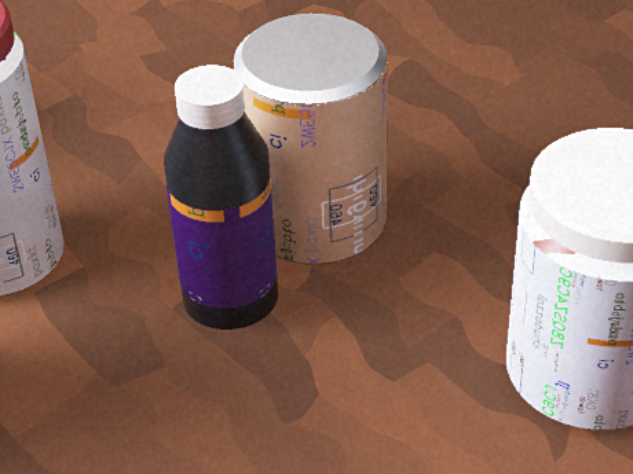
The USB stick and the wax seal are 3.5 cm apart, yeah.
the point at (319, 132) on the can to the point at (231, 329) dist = 10.8 cm
